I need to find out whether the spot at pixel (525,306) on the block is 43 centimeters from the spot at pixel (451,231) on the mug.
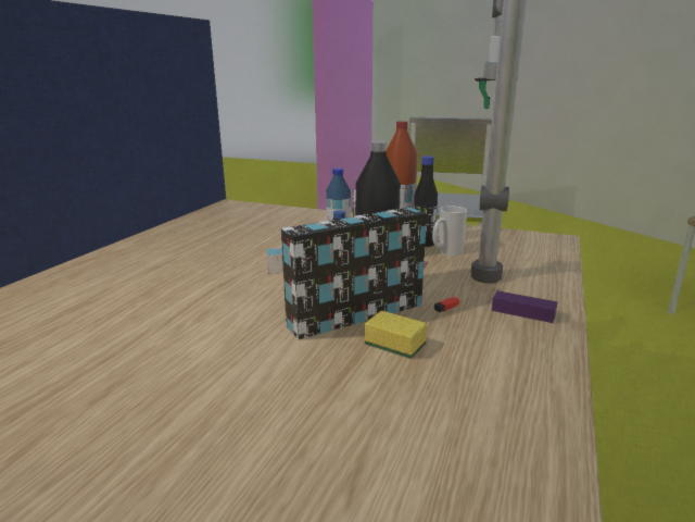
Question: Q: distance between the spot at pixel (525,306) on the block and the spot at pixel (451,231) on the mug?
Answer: About 34.8 centimeters

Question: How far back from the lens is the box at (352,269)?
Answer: About 90 centimeters

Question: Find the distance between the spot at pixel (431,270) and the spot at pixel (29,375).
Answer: About 81.3 centimeters

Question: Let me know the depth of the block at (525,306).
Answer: About 95.6 centimeters

